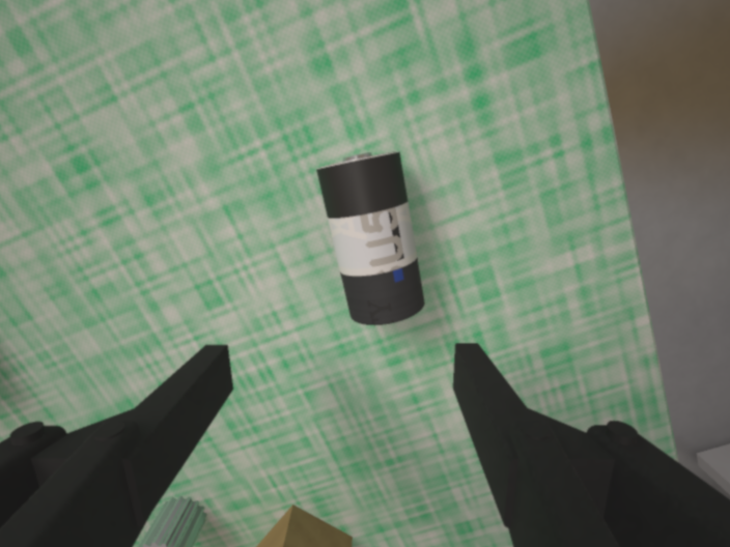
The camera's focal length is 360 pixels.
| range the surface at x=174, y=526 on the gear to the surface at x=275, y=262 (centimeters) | 12.3 |
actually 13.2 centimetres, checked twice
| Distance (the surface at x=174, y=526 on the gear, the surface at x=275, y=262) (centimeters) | 13.2 |
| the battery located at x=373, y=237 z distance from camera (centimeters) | 11.1 |
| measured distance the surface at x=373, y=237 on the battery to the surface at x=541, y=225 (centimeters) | 7 |
